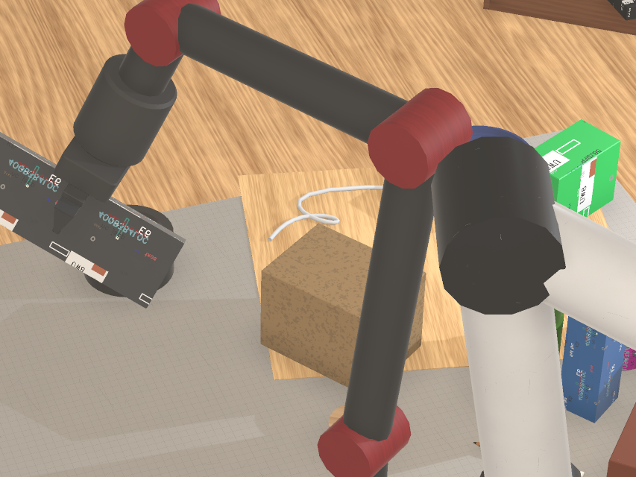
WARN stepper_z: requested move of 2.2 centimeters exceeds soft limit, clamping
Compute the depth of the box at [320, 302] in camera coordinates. 222 centimeters
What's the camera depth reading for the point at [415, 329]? 229 centimeters
